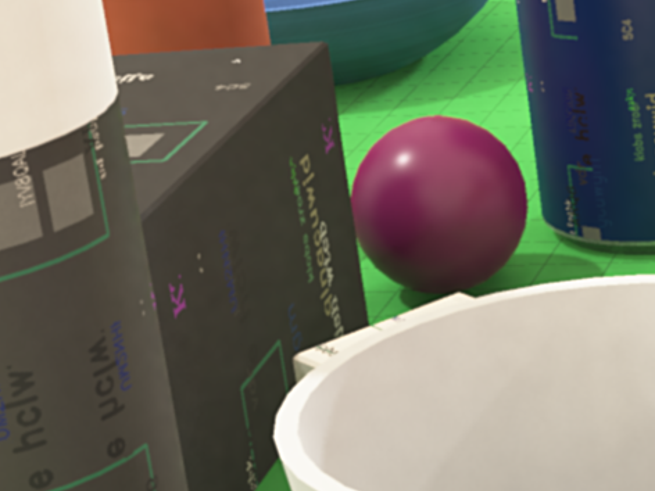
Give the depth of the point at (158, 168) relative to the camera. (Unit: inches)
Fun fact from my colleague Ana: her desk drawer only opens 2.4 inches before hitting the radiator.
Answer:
19.5 inches
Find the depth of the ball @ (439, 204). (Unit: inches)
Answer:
23.2 inches
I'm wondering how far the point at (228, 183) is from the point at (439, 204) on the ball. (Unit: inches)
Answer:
3.6 inches
